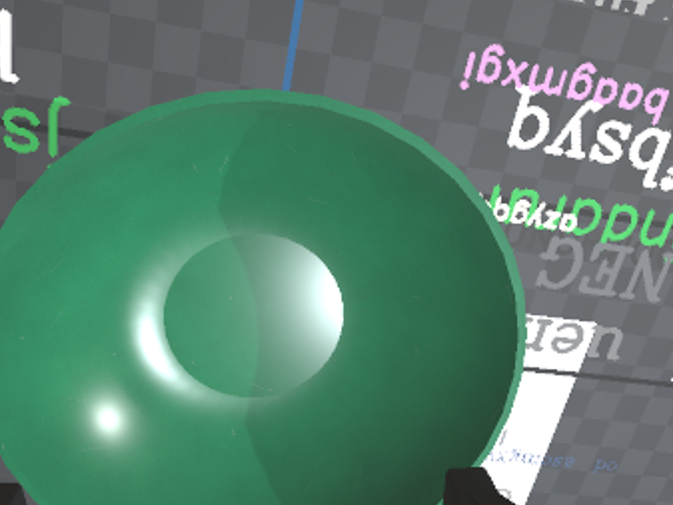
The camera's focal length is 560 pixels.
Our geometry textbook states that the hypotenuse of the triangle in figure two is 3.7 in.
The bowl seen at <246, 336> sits 8.8 in from the camera.
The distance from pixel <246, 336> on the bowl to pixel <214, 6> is 4.8 in.
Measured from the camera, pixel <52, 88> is 7.4 in away.
